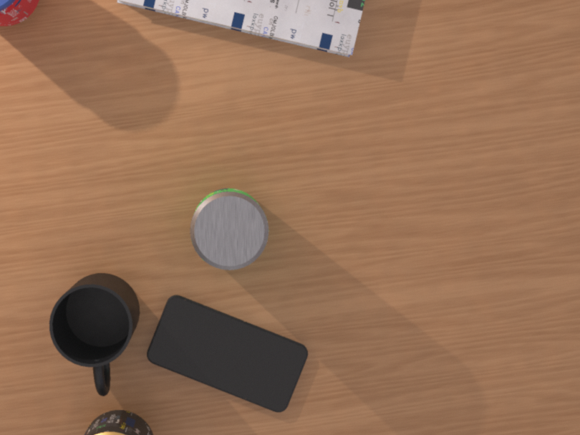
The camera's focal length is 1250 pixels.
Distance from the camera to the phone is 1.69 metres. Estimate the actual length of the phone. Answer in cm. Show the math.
Depth = 169.0 cm (from the question)
Endpoints: (157, 326), (297, 381)
Span in the image = √((297 - 157)² + (381 - 326)²) = 150 px
Actual span = depth · span in the image / focal length = 169.0 · 150 / 1250 = 20.3 cm
